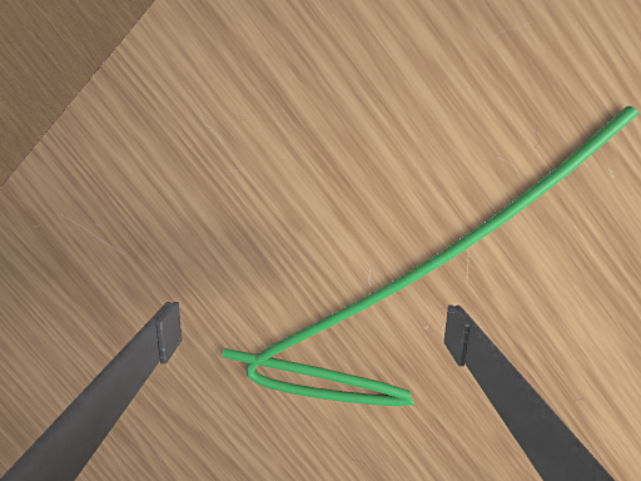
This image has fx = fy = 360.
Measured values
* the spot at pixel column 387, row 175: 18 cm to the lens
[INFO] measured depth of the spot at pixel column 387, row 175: 18 cm.
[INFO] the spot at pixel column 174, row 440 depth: 24.8 cm.
